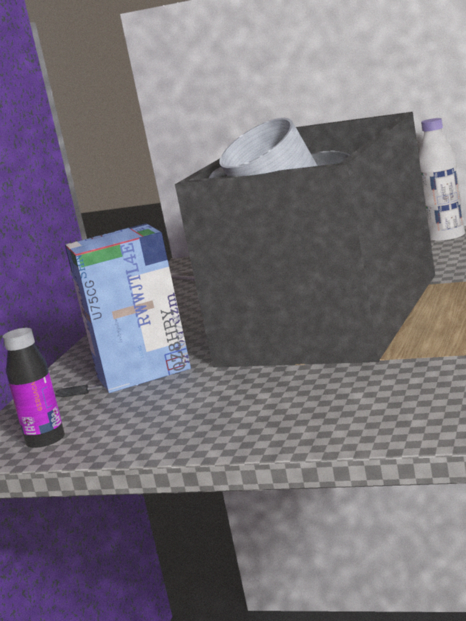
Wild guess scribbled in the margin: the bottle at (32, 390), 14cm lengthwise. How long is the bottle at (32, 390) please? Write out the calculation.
Distance ≈ 108.8 cm
Edge pixels: (15, 329), (47, 445)
Apparent span = √((47 − 15)² + (445 − 329)²) = 120 px
Focal length ≈ 1050 px
Physical span = distance × apparent span / focal length = 108.8 × 120 / 1050 = 12.4 cm
